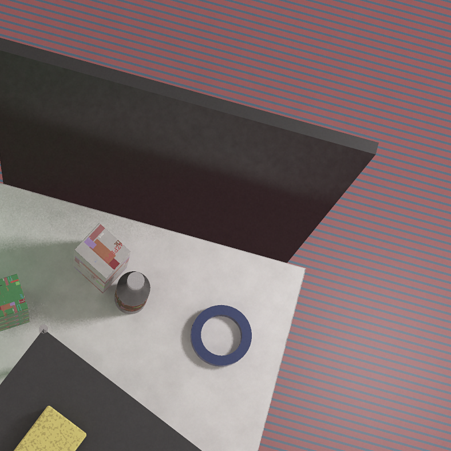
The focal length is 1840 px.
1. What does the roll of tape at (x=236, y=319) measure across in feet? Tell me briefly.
0.4 feet or so.
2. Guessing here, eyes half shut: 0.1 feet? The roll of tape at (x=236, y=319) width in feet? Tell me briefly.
Something like 0.4 feet.
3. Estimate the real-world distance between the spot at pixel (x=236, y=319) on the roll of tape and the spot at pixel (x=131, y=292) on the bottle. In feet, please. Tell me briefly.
Straight line: 0.8 feet.
